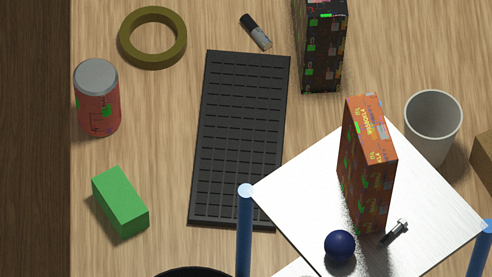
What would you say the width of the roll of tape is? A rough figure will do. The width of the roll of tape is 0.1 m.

0.1 m

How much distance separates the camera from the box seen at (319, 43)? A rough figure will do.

2.5 m

